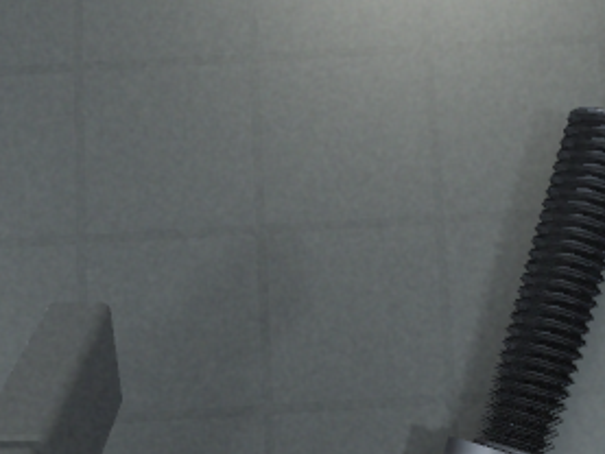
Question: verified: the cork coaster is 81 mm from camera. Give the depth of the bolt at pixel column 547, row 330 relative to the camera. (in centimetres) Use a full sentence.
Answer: The z-distance from the camera to the bolt at pixel column 547, row 330 is 26.5 centimeters.

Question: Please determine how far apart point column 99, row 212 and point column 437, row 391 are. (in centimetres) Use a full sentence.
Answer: Measured point to point, point column 99, row 212 and point column 437, row 391 are 9.7 centimeters apart.

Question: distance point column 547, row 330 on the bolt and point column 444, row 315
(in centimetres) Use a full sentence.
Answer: The distance from point column 547, row 330 on the bolt to point column 444, row 315 is 3.3 centimeters.

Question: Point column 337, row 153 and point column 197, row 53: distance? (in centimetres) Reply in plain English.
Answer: Straight-line distance, point column 337, row 153 to point column 197, row 53: 4.5 centimeters.

